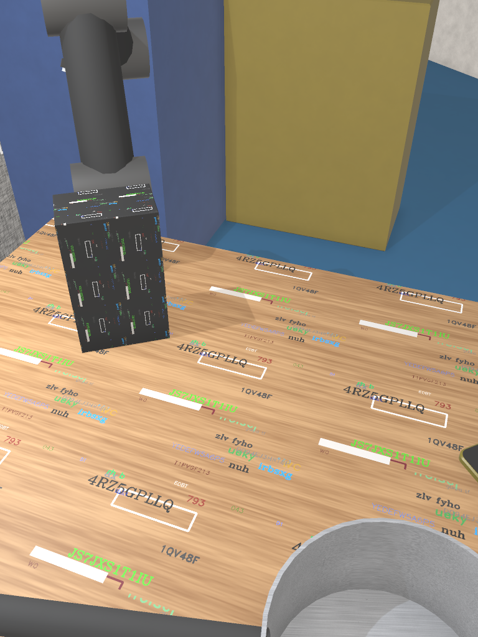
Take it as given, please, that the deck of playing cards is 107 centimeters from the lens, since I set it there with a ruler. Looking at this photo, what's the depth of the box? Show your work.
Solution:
Physical span ≈ 10.1 cm
Edge pixels: (65, 274), (162, 260)
Span in the image = √((162 − 65)² + (274 − 260)²) = 98 px
Focal length ≈ 610 px
Depth = focal length × physical span ÷ span in the image = 610 × 10.1 ÷ 98 = 62.9 cm
